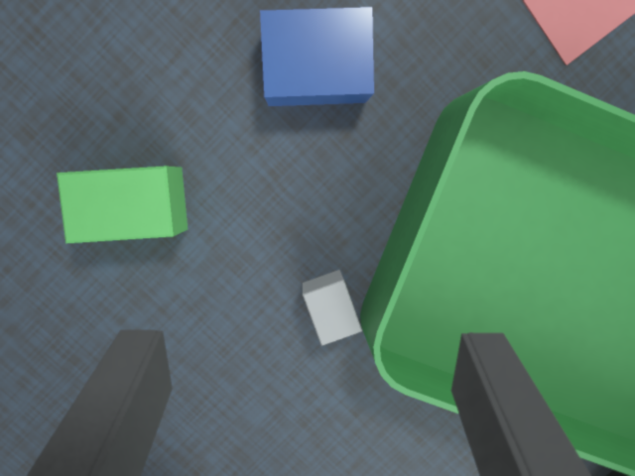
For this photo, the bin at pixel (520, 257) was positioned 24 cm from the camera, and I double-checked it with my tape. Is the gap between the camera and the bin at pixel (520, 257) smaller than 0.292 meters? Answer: yes
